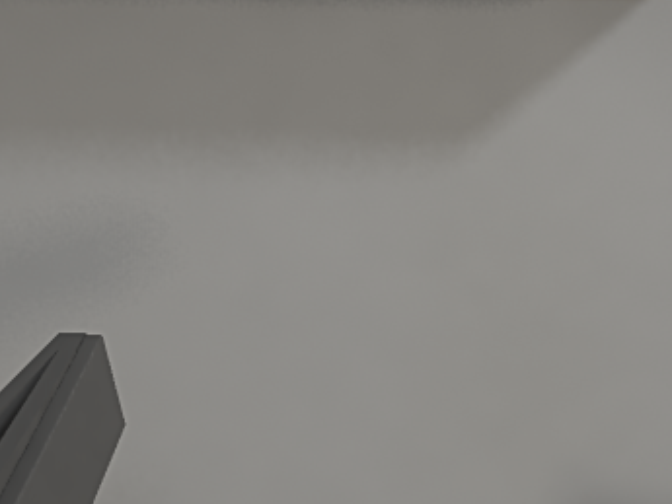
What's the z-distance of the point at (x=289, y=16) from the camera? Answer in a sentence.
I'd say 166 mm.

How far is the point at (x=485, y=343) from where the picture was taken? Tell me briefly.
Somewhere near 211 mm.

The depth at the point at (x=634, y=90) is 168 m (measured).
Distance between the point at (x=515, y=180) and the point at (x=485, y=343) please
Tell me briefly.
Just about 47 mm.

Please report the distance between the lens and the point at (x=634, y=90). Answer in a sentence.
I think there's been a mix-up: it looks like 168 mm, not 168 m.

